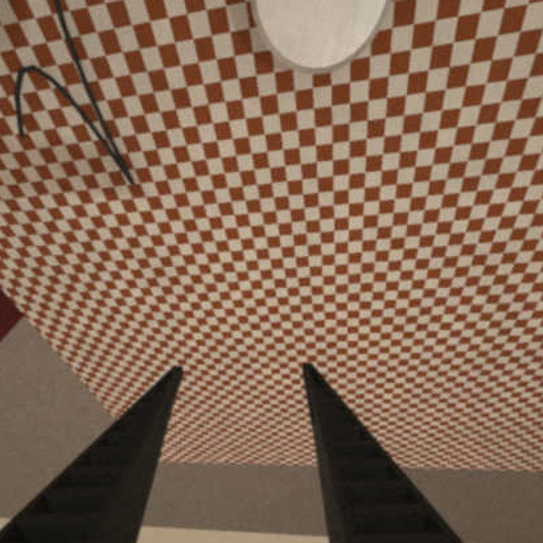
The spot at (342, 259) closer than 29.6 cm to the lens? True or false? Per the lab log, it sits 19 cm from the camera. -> True.
